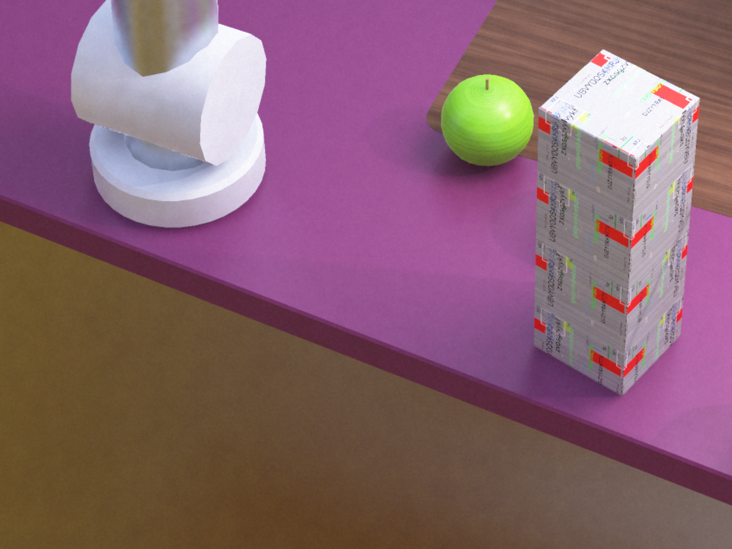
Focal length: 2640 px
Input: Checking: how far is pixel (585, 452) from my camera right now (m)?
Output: About 2.6 metres
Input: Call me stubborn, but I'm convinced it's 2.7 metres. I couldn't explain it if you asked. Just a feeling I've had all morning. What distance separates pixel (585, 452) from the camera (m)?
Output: About 2.6 metres
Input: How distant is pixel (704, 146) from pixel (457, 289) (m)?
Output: About 0.2 metres
